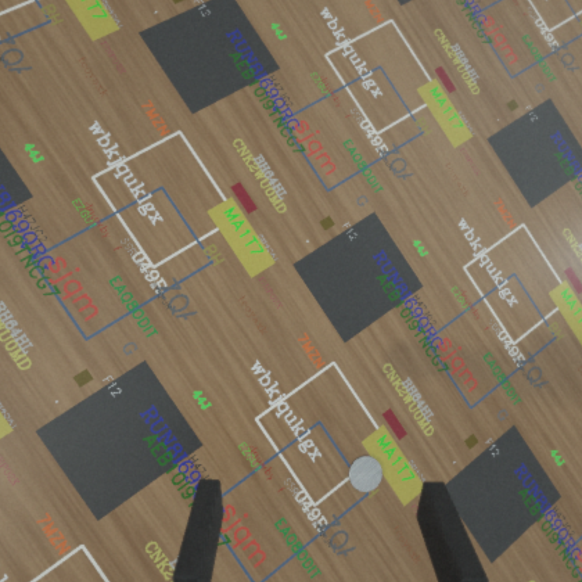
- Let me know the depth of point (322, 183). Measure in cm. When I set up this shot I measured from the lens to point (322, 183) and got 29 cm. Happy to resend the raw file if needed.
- 29 cm
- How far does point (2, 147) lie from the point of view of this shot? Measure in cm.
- around 25.2 cm
